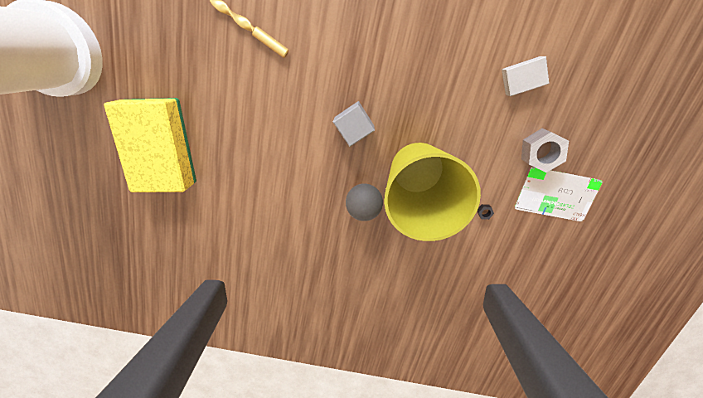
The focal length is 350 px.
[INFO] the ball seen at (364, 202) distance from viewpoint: 0.373 metres
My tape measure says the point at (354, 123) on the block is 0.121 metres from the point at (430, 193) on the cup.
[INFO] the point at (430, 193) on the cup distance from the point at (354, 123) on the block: 0.121 metres
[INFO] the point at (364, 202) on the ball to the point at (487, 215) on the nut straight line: 0.156 metres
